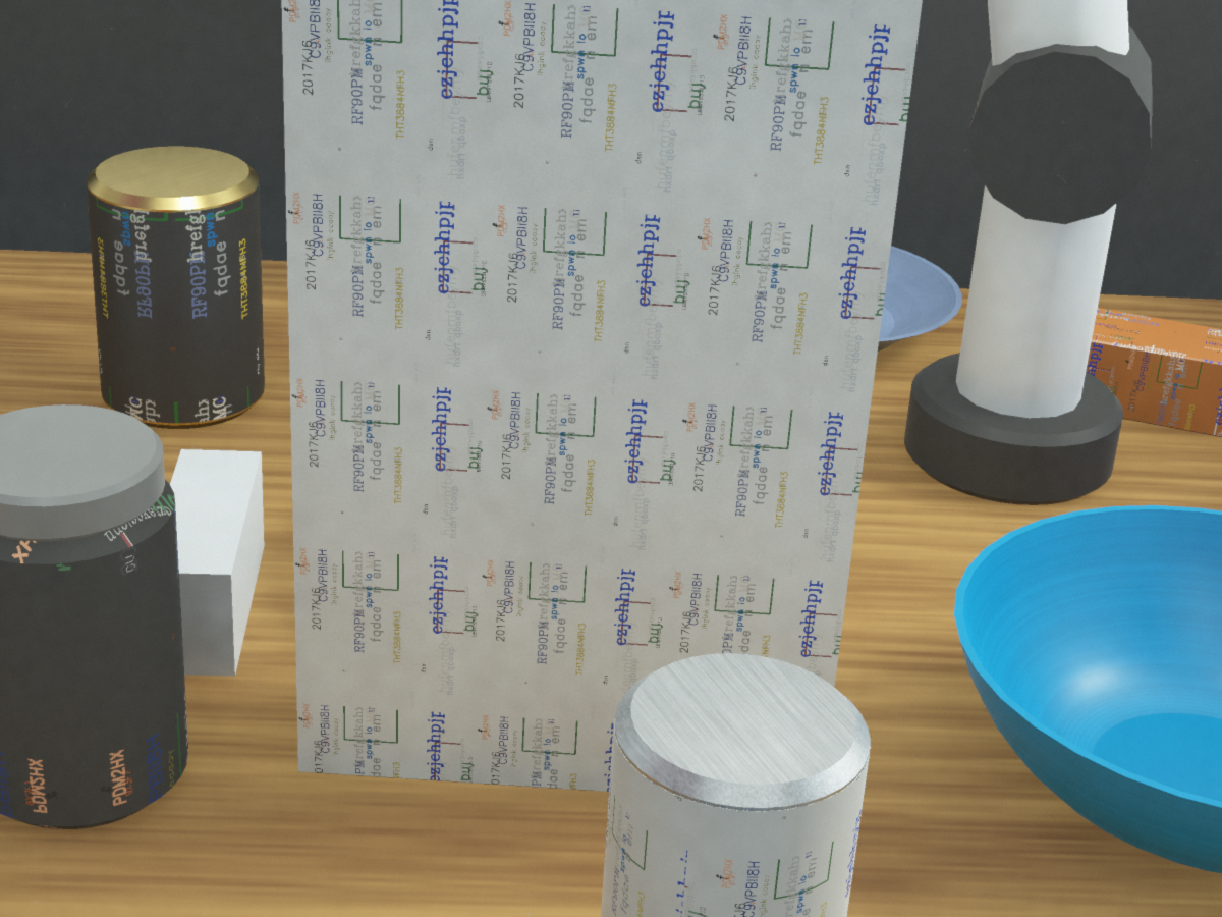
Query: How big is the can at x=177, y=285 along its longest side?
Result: 12.6 cm
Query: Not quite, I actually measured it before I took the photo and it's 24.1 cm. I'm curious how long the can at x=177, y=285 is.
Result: 24.1 cm
